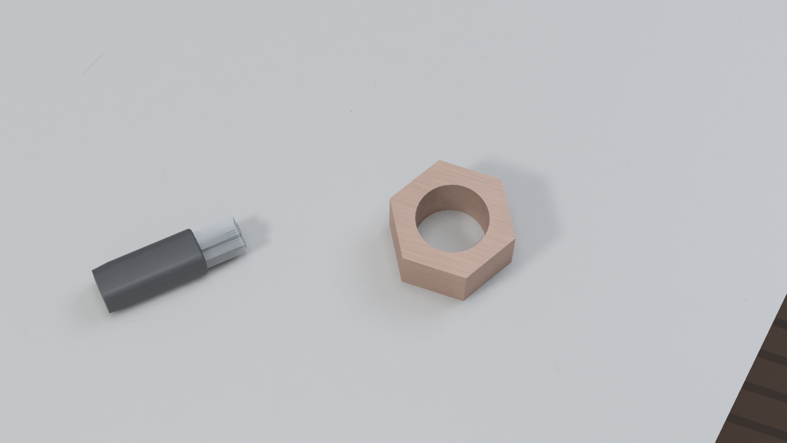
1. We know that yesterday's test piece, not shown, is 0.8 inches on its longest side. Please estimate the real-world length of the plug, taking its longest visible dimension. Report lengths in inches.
2
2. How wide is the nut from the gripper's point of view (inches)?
1.6
